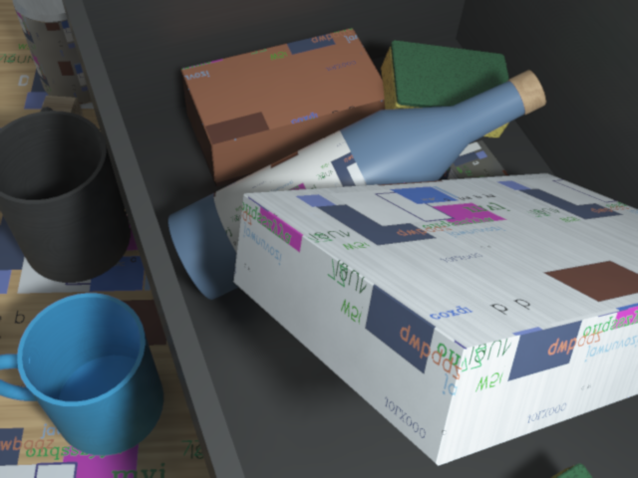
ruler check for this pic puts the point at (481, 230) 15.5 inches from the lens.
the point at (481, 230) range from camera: 15.5 inches.
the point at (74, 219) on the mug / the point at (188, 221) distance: 3 inches.
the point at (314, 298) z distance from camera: 13.6 inches.
